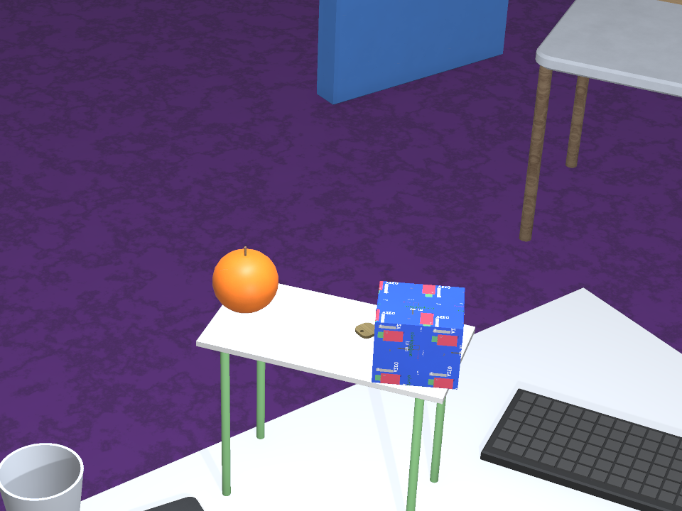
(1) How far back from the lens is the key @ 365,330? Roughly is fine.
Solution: Approximately 1.5 m
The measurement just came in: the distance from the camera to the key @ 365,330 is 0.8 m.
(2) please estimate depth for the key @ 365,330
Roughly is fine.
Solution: 0.8 m
